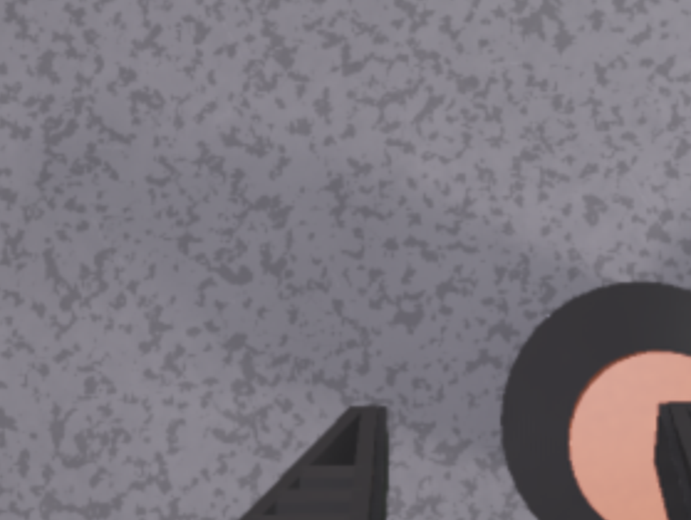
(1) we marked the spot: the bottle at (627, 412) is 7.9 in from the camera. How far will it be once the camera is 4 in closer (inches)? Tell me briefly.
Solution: It works out to 3.9 in.
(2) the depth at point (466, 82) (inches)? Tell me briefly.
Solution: Point (466, 82) sits 14 in from the camera.
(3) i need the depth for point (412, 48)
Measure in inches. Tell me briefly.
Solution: The depth at point (412, 48) is 14.1 in.
